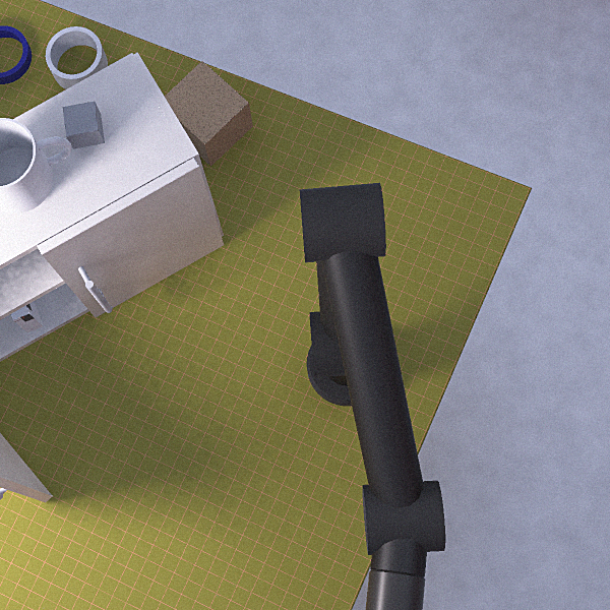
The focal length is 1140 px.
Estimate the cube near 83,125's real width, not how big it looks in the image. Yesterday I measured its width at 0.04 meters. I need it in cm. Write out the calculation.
Physical size: about 4.0 cm, as given
So the width is 4.0 cm.
